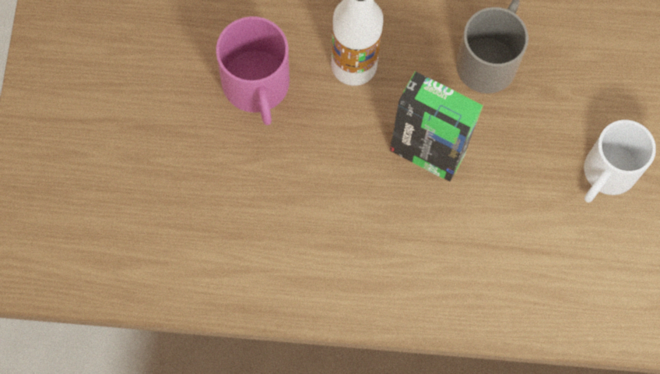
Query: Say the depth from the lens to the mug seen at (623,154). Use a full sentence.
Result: Measured from the camera, the mug seen at (623,154) is 1.59 m away.
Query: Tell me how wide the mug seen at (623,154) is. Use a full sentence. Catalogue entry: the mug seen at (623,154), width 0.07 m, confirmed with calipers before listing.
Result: Edge to edge, the mug seen at (623,154) spans 0.07 m.
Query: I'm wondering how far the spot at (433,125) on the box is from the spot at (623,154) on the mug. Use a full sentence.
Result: A string stretched from the spot at (623,154) on the mug to the spot at (433,125) on the box would measure 0.32 m.
